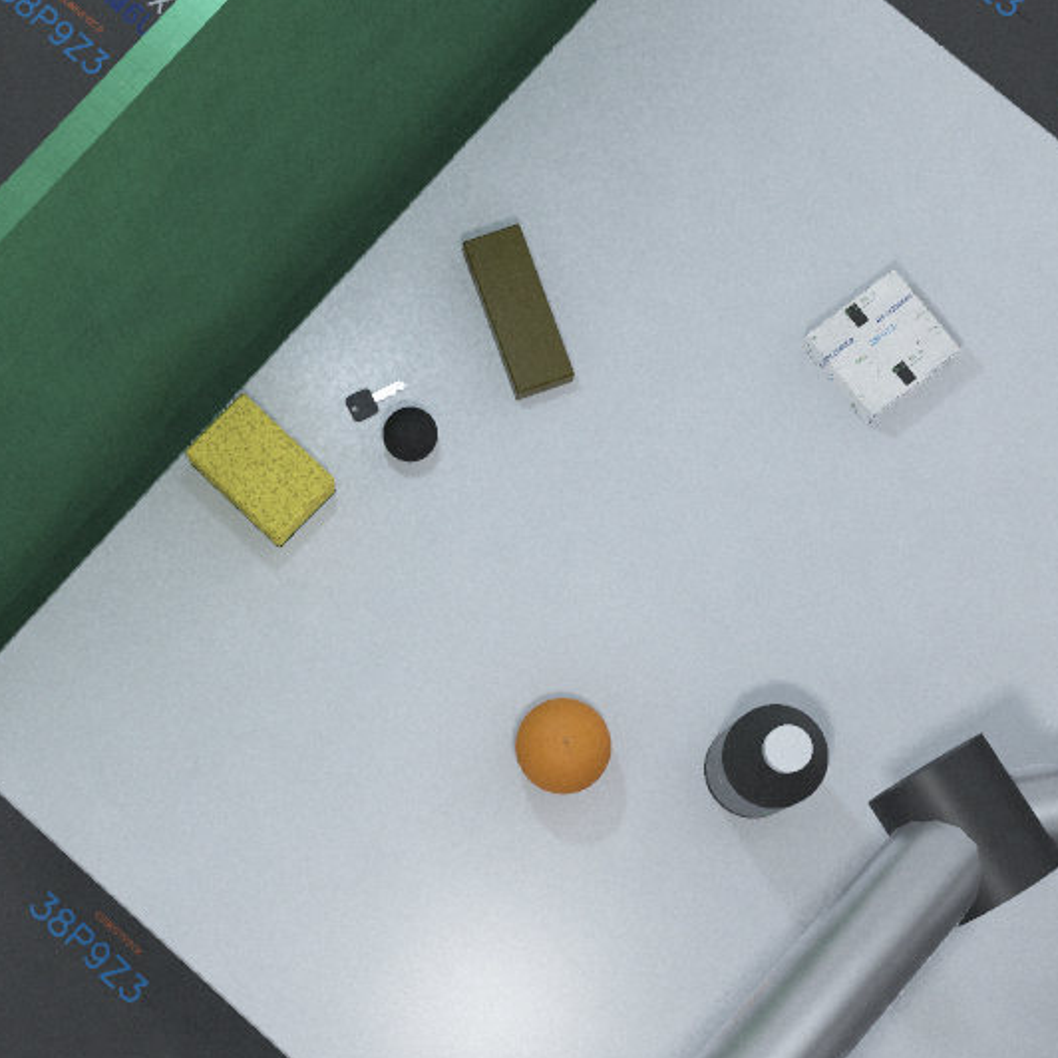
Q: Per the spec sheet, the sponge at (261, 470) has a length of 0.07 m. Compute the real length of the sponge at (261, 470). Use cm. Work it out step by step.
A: True span ~ 7.0 cm (your figure)
So the length is 7.0 cm.
